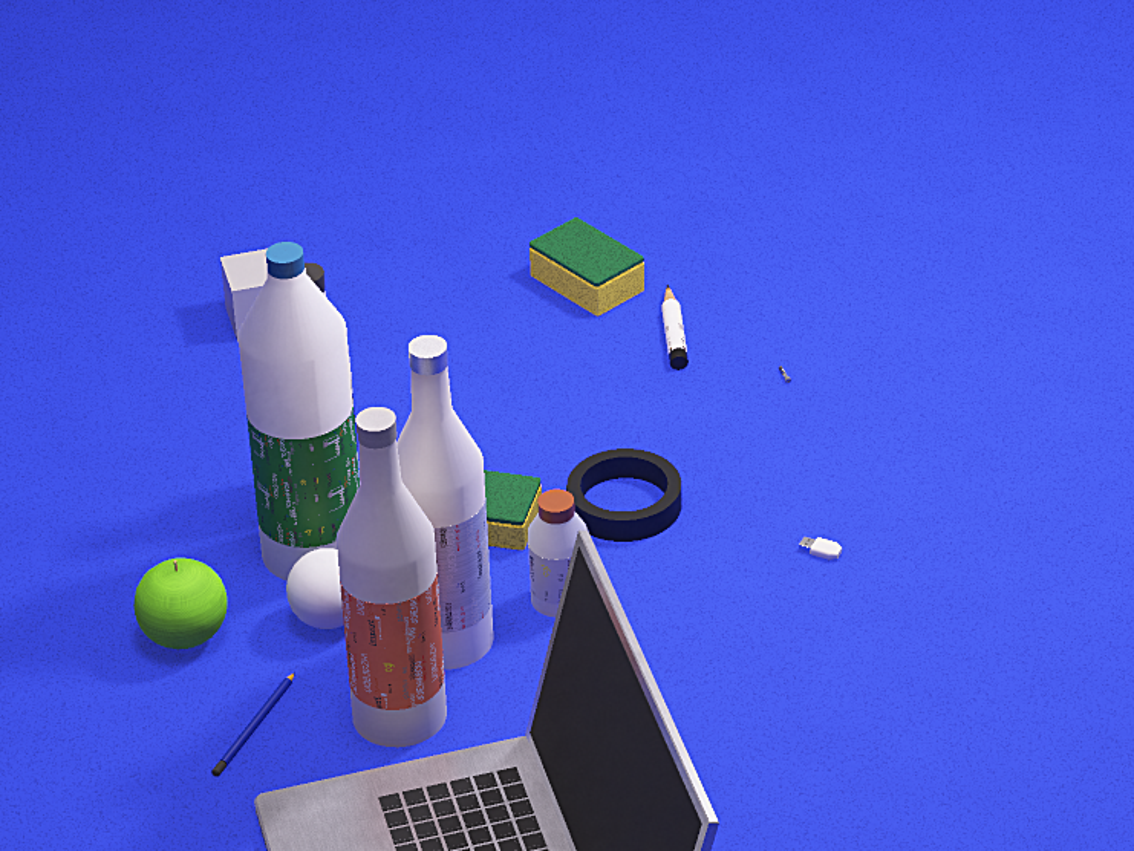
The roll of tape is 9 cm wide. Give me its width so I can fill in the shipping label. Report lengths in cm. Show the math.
Actual span = 9.0 cm (as stated)
There's nothing to calculate: the width is 9.0 cm.
